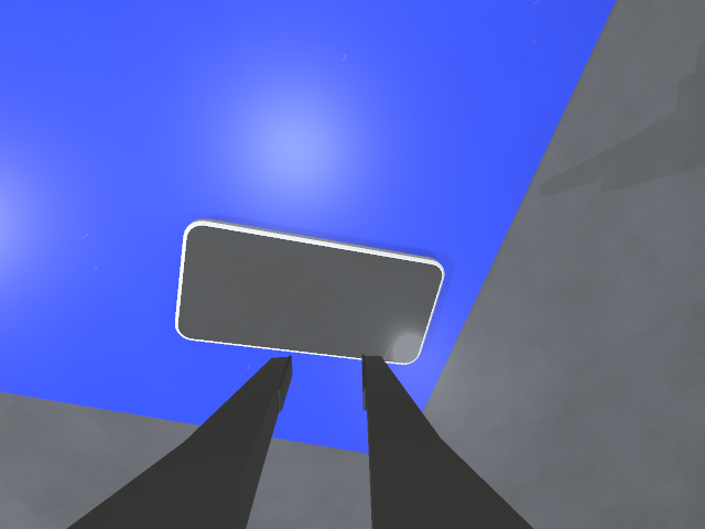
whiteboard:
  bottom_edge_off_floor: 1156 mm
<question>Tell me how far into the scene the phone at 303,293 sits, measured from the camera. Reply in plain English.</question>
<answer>In camera coordinates, the phone at 303,293 has a depth of 237 mm.</answer>
